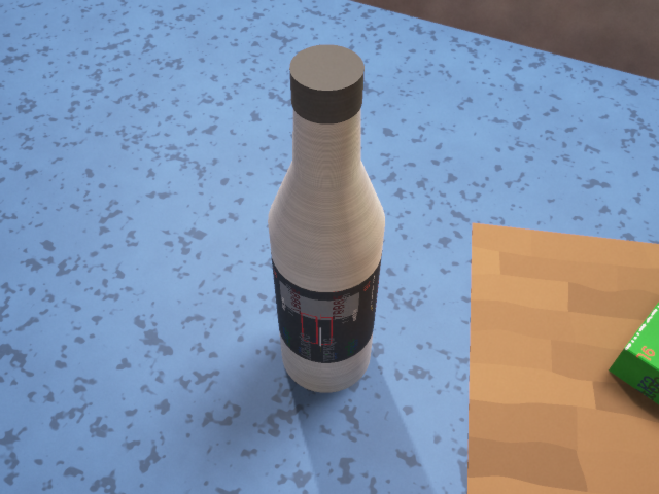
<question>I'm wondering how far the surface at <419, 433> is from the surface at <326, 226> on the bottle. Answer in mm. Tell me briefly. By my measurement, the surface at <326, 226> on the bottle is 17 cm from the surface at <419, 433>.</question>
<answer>It's 170mm.</answer>
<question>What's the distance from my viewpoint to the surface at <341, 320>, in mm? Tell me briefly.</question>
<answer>355mm.</answer>
